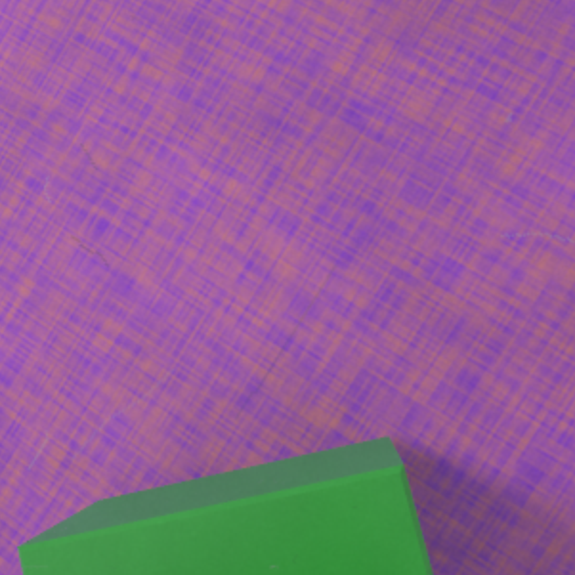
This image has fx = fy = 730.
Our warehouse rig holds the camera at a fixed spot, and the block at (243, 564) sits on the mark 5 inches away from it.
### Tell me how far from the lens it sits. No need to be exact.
5 inches

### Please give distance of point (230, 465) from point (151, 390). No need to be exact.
1 inch

